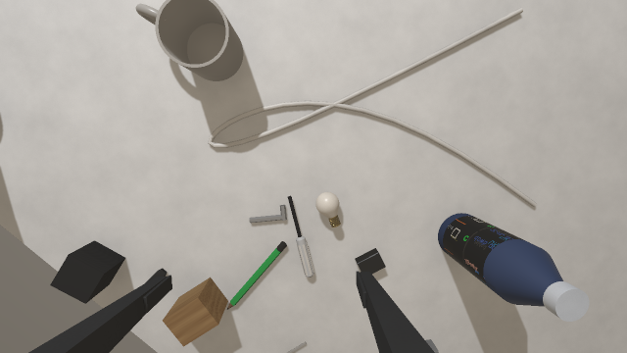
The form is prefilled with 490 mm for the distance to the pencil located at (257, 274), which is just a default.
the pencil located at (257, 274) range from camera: 403 mm.
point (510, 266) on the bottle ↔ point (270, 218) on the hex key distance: 276 mm.
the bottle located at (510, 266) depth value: 289 mm.
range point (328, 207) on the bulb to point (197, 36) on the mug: 266 mm.
